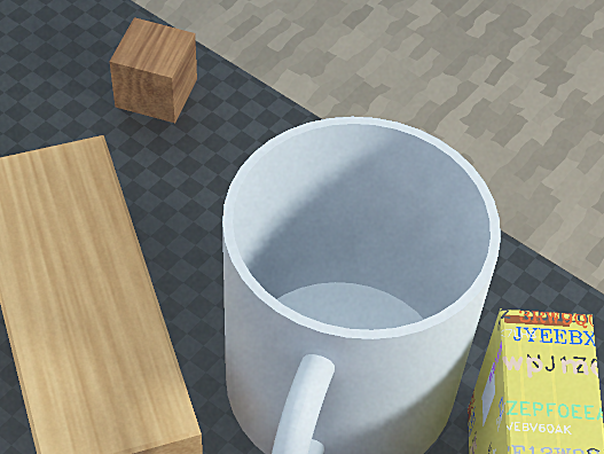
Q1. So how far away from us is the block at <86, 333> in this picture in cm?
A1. approximately 39.5cm

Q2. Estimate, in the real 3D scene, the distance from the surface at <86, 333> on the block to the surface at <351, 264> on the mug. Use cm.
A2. approximately 10.5cm

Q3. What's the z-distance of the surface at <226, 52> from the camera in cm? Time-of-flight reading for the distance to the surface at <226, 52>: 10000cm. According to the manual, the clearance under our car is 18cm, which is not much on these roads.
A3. It looks closer to 160.4cm, so I'd double-check that 10000cm.

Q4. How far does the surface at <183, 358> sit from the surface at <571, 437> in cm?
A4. approximately 15.1cm

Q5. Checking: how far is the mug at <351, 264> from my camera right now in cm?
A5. approximately 44.8cm

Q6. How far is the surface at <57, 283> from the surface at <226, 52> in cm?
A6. approximately 122.3cm

